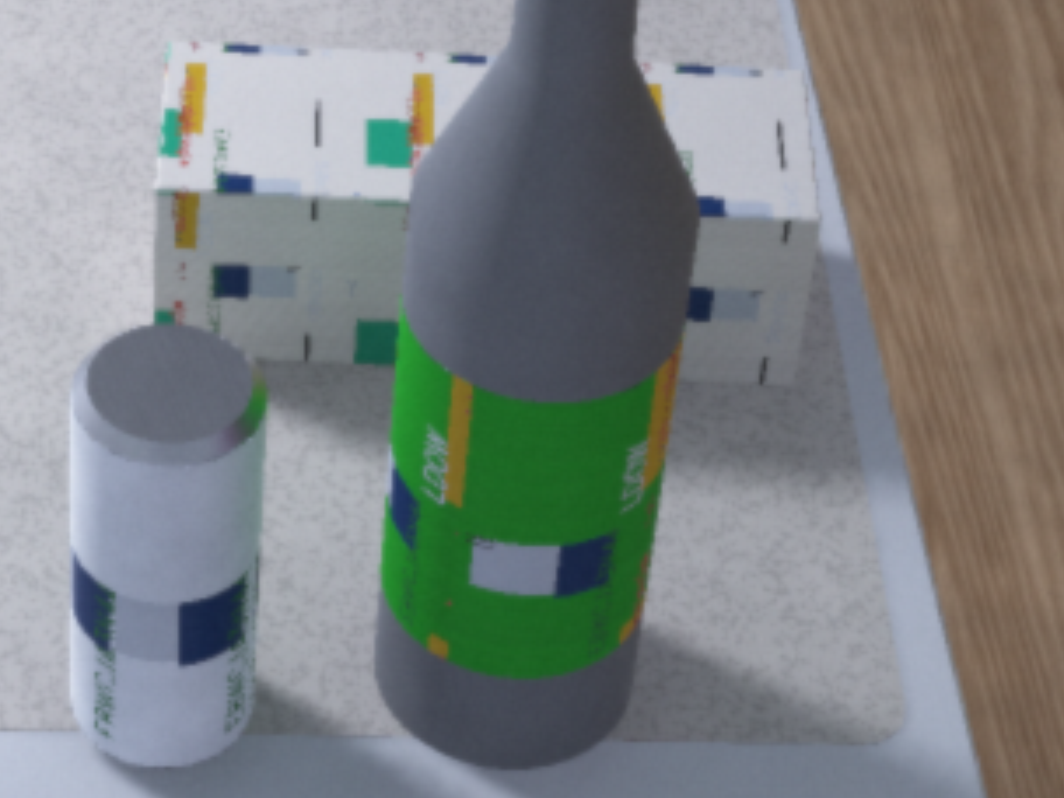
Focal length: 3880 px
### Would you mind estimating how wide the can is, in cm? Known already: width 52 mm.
5.2 cm.

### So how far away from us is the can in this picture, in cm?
Roughly 105 cm.

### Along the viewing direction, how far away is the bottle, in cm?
Roughly 100.6 cm.

